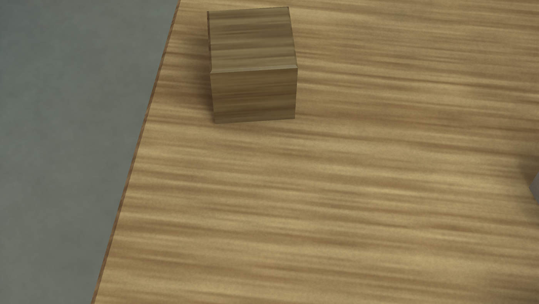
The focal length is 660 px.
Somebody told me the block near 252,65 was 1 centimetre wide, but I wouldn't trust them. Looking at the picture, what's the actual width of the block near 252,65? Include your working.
Depth ~ 25.2 cm
Opposite edges: (209, 67), (297, 61)
Apparent span = sqrt((297 - 209)**2 + (67 - 61)**2) = 88 px
Real span = depth * apparent span / focal length = 25.2 * 88 / 660 = 3.4 cm
